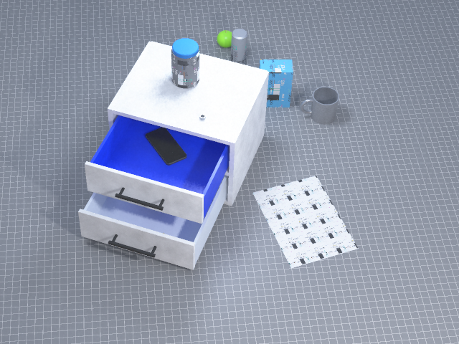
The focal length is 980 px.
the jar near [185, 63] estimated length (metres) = 0.15
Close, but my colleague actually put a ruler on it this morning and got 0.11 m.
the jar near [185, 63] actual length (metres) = 0.11
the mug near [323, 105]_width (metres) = 0.09
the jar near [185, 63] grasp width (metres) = 0.06
